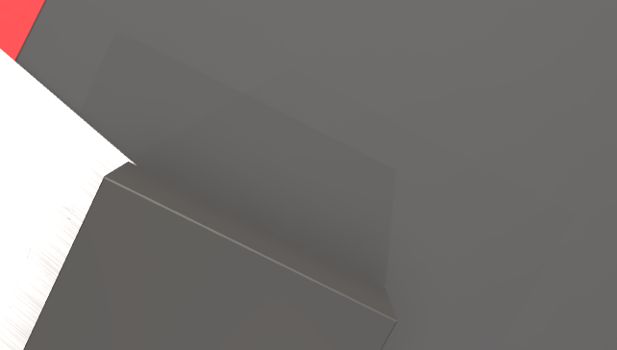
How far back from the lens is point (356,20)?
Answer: In camera coordinates, point (356,20) has a depth of 0.383 m.
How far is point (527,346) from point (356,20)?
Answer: In the real scene, point (527,346) and point (356,20) are separated by 0.205 m, point to point.
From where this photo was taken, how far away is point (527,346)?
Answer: The depth of point (527,346) is 0.413 m.
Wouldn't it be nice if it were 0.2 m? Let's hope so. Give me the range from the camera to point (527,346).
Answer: The camera sees point (527,346) at a depth of 0.413 m.
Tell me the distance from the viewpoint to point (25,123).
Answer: Relative to the camera, point (25,123) sits at a depth of 0.388 m.
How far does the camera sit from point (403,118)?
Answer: The z-distance from the camera to point (403,118) is 0.391 m.
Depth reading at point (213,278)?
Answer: Seen from the camera, point (213,278) lies at a depth of 0.35 m.
